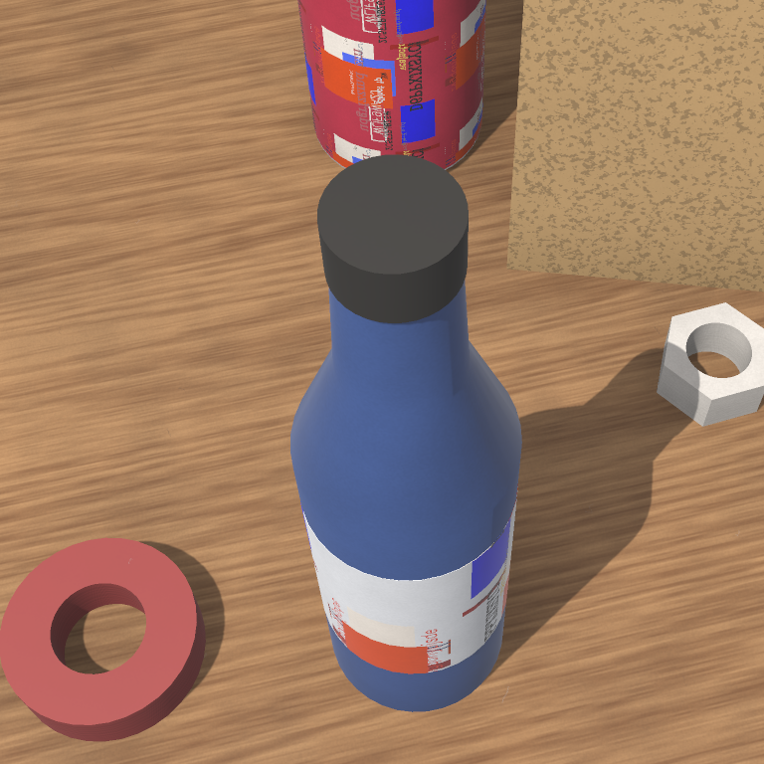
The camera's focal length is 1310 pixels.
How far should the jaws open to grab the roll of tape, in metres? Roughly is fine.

0.07 m

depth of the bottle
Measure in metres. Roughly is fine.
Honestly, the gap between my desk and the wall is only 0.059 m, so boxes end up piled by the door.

0.3 m

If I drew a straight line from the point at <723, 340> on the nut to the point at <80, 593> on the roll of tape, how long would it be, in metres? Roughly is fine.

0.26 m

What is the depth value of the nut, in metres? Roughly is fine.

0.5 m

